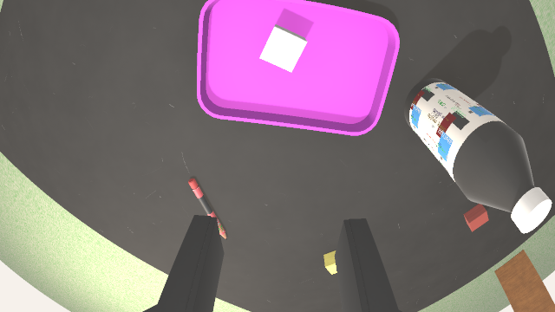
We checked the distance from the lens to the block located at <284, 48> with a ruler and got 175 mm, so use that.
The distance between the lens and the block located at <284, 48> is 175 mm.
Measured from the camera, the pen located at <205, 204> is 283 mm away.
